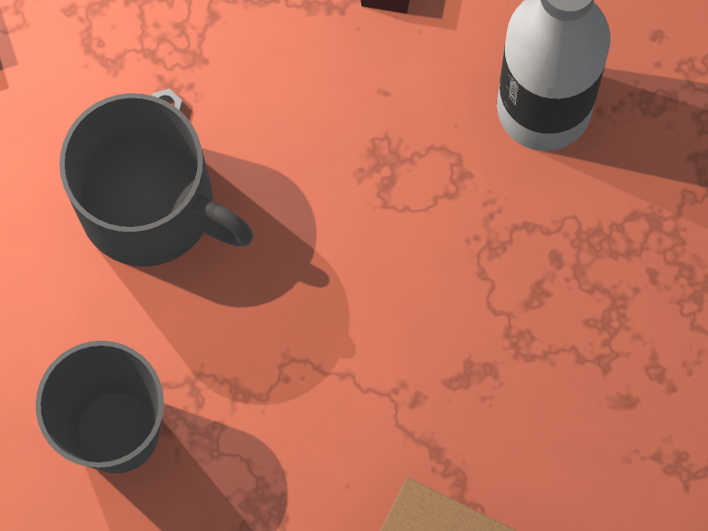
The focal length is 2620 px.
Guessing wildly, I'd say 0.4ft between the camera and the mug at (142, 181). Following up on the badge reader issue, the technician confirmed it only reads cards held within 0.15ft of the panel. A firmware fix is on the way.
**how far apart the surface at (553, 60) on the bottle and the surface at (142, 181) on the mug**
1ft

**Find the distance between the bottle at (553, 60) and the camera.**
4.9ft

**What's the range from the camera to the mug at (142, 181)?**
5.4ft

